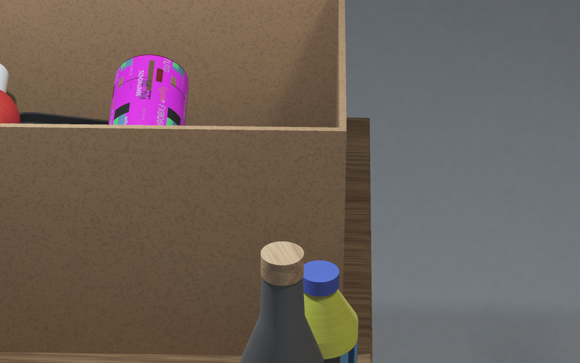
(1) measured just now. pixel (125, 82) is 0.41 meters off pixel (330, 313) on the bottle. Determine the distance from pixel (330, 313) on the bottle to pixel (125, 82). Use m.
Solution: 0.41
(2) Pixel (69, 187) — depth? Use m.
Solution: 1.82
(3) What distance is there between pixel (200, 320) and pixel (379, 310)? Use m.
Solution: 1.82
